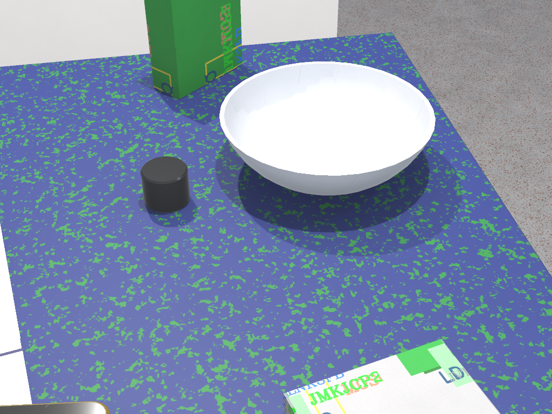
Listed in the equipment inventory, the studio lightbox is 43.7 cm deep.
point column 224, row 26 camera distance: 65.4 cm
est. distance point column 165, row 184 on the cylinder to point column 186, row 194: 2.1 cm
